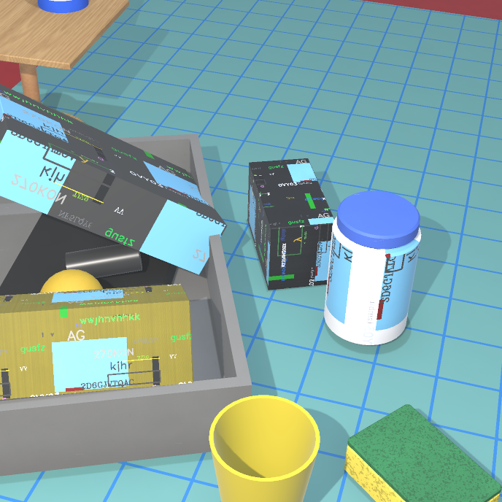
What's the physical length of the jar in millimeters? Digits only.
147
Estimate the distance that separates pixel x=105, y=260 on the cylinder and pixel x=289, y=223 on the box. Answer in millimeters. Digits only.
182
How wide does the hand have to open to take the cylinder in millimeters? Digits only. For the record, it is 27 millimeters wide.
27
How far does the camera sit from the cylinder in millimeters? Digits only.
830
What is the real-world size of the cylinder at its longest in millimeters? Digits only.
70
